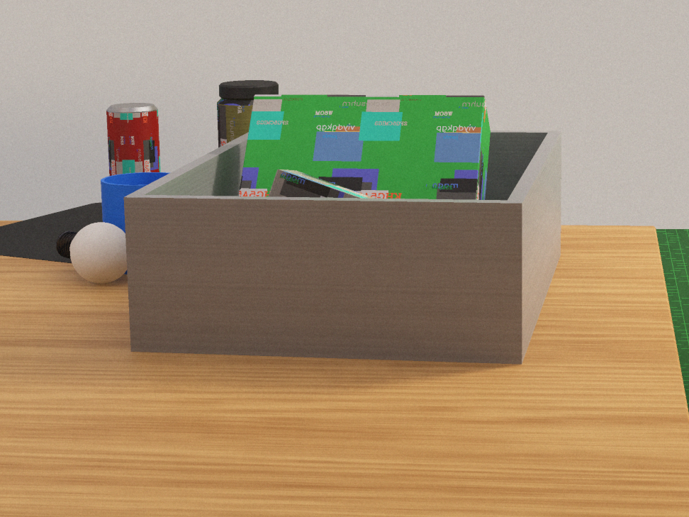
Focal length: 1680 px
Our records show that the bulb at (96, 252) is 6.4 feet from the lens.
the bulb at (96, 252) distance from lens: 6.4 feet.
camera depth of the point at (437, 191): 6 feet.
